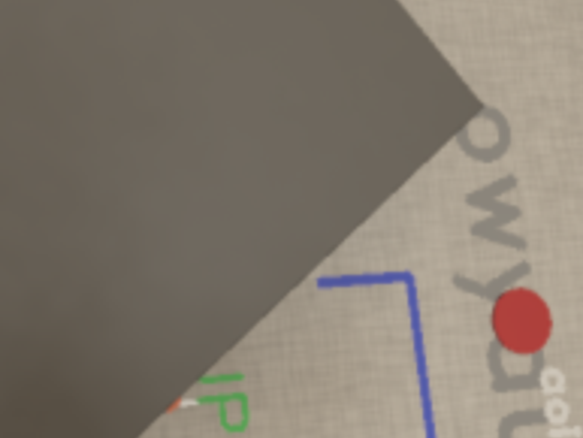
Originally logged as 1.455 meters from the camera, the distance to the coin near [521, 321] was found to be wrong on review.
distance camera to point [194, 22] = 0.268 meters
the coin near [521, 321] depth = 0.34 meters
